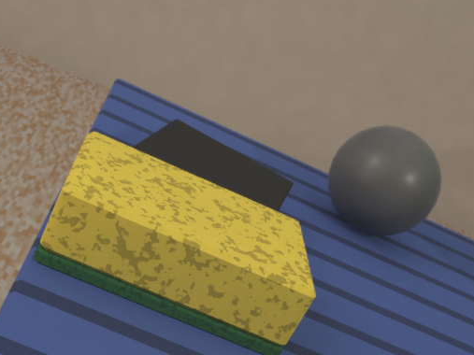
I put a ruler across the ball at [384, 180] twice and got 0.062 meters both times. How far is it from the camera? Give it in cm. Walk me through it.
True size ≈ 6.2 cm (from the question)
Edge pixels: (328, 180), (440, 180)
Apparent size = 440 - 328 = 112 px
Focal length ≈ 780 px
Depth = focal length · true size / apparent size = 780 · 6.2 / 112 = 43.2 cm
